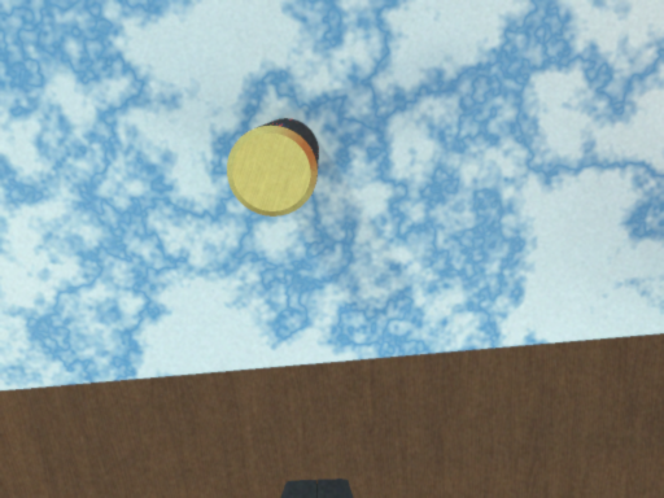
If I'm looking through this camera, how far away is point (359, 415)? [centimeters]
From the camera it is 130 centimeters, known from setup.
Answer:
130 cm
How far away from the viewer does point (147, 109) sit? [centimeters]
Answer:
roughly 43.5 cm
